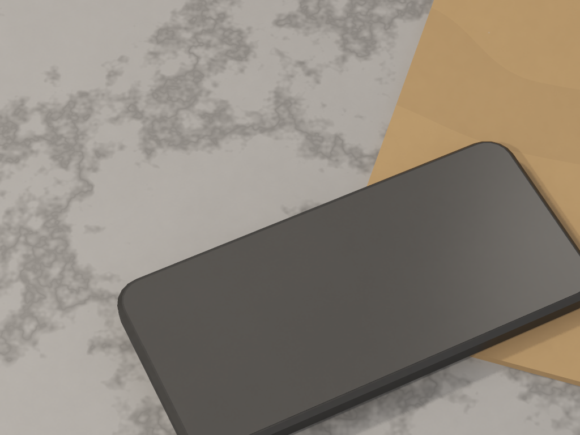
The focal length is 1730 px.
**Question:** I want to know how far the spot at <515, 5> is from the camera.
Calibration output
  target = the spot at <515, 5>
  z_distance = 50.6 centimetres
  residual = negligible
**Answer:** That's 50.6 centimetres.

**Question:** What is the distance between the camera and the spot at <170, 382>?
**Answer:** Depth: 42.9 centimetres.

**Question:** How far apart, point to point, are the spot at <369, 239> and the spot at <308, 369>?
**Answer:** Straight line: 4.2 centimetres.

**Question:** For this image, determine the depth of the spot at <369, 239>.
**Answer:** 45.2 centimetres from the camera.

